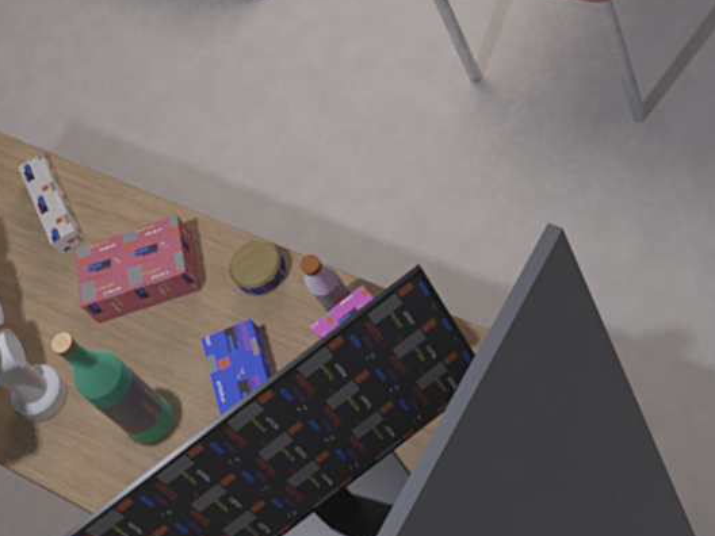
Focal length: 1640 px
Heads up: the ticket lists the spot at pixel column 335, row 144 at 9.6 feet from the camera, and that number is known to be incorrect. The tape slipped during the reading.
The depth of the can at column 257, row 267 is 8.4 feet.
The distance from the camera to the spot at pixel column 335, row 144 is 11.8 feet.
